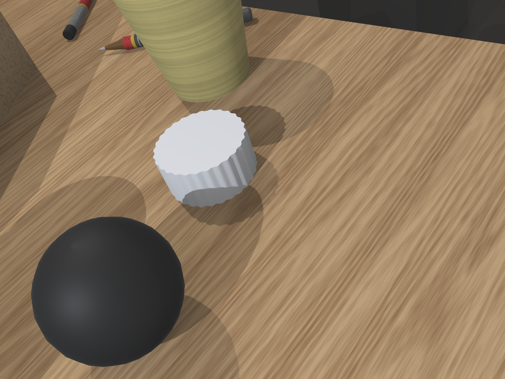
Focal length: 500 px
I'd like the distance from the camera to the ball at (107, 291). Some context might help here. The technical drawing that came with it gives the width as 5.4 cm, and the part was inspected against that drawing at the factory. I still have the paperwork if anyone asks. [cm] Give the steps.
True span = 5.4 cm (as stated)
Opposite edges: (40, 328), (175, 254)
Span in pixels = √((175 − 40)² + (328 − 254)²) = 154 px
Depth = focal length × true span ÷ span in pixels = 500 × 5.4 ÷ 154 = 17.5 cm
